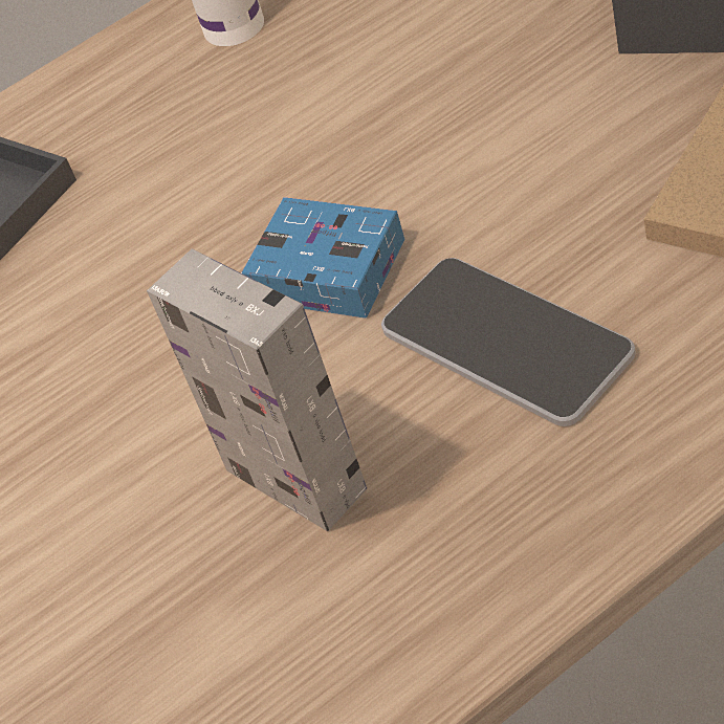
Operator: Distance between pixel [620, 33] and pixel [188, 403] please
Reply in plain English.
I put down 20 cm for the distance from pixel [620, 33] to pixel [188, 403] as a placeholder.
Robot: The 3D distance between pixel [620, 33] and pixel [188, 403] comes to 42.4 cm.
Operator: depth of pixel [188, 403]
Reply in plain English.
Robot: The depth at pixel [188, 403] is 109 cm.
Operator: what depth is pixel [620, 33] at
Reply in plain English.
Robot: The depth of pixel [620, 33] is 121.3 cm.
